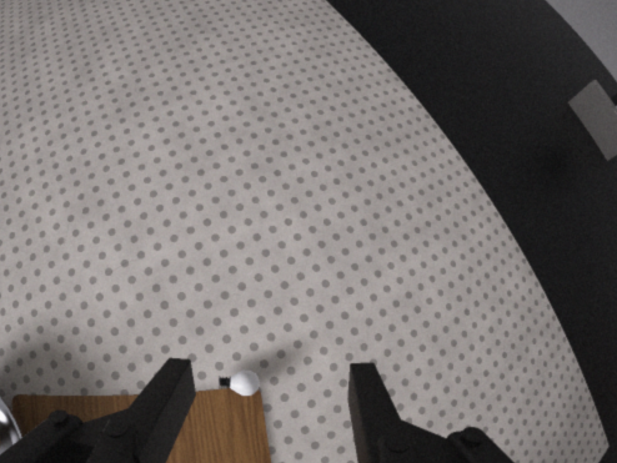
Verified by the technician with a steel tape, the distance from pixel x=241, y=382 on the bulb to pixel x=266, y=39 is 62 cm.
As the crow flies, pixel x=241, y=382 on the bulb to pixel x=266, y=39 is 62 cm.
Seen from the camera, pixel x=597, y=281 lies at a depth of 186 cm.
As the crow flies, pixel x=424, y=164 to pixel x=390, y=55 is 181 cm.
